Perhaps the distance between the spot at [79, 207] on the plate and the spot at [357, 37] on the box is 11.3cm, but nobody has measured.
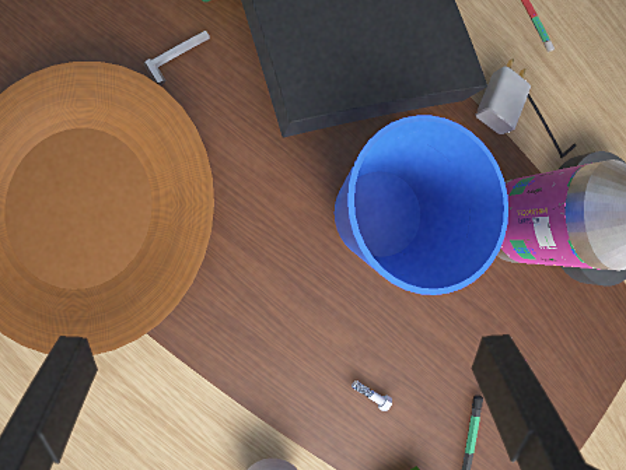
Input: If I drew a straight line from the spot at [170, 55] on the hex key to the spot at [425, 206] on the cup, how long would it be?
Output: My estimate is 19.5cm.
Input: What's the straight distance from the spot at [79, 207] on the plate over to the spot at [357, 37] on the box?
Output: My estimate is 20.4cm.
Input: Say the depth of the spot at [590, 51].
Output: Roughly 33.7cm.
